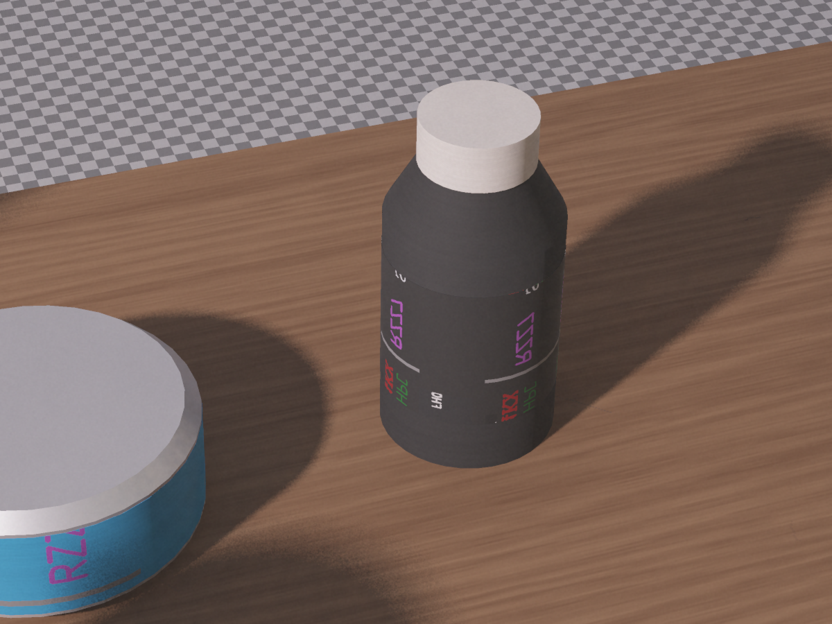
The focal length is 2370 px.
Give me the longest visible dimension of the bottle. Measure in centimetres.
About 10.2 centimeters.
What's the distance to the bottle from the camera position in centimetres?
About 57.6 centimeters.
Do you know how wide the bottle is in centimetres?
About 4.5 centimeters.
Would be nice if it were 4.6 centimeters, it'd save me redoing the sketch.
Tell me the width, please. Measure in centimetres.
About 4.5 centimeters.
